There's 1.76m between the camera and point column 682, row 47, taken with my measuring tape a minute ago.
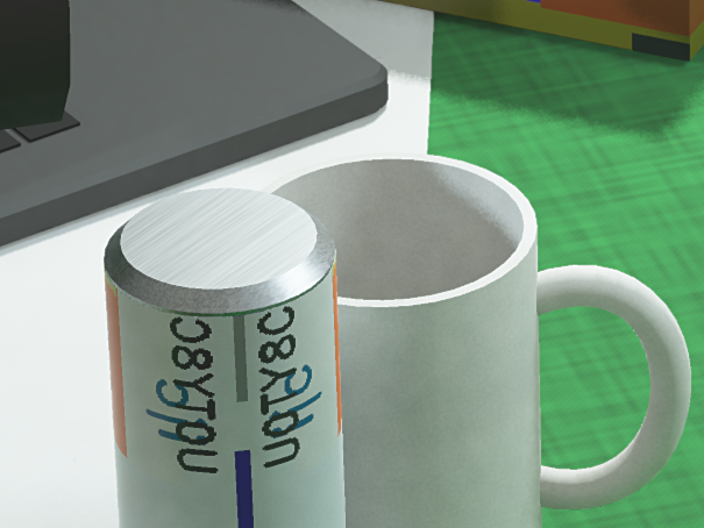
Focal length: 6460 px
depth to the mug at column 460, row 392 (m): 1.49
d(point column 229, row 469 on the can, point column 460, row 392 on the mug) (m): 0.08
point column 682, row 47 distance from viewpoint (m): 1.76
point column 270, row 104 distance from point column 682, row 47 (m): 0.12
